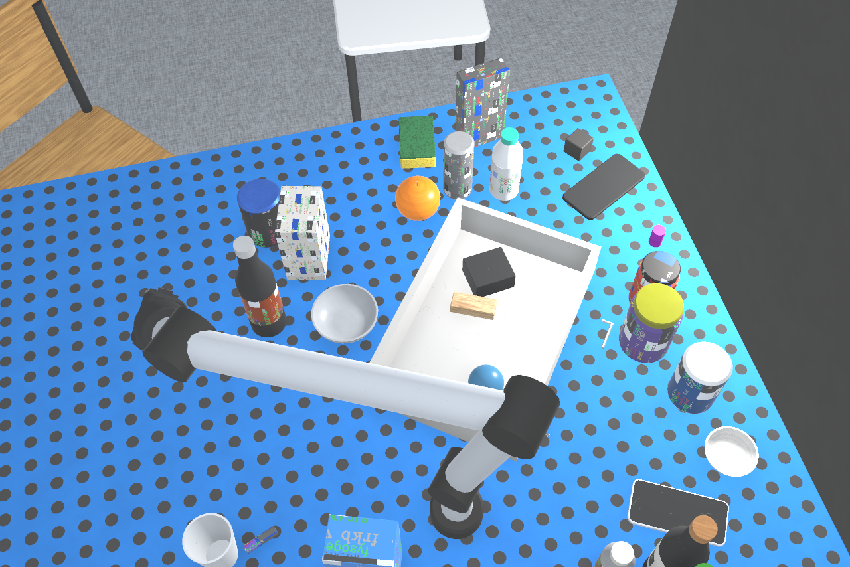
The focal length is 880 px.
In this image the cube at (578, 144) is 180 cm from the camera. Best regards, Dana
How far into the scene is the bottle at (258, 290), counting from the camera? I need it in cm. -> Approximately 148 cm.
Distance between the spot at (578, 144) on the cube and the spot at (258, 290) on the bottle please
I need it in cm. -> Approximately 74 cm.
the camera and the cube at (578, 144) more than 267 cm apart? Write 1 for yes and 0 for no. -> 0
